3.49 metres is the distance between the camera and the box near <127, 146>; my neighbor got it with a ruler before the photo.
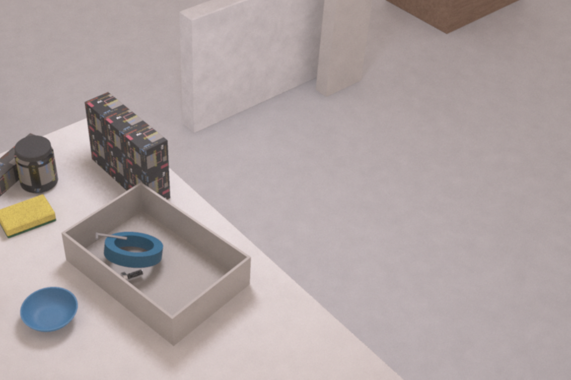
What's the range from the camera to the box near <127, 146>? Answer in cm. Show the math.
Depth = 349.0 cm (as stated)
Answer: 349.0 cm
